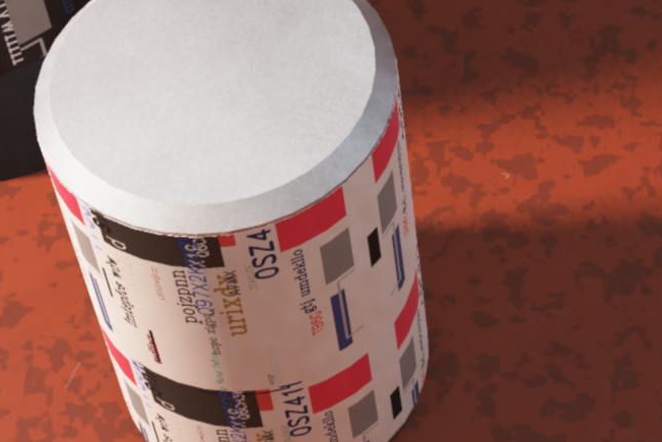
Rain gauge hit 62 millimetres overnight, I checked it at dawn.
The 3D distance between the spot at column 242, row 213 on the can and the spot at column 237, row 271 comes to 16 millimetres.
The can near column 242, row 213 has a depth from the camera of 407 millimetres.
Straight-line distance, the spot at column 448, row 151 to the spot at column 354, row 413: 98 millimetres.
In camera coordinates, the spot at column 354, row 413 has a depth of 474 millimetres.
